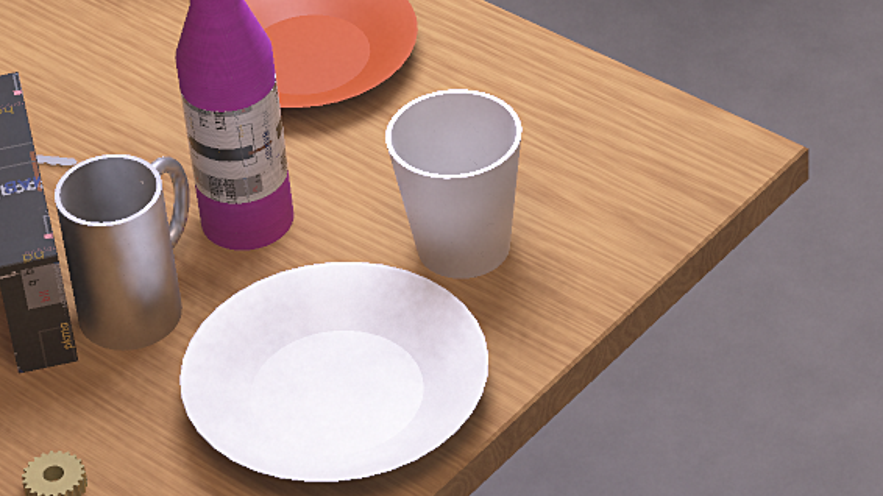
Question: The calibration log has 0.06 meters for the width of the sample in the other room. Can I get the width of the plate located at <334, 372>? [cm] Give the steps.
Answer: Depth ≈ 190.0 cm
Opposite edges: (181, 372), (487, 372)
Size in the image = 487 - 181 = 306 px
Focal length ≈ 3190 px
Physical size = depth · size in the image / focal length = 190.0 · 306 / 3190 = 18.2 cm
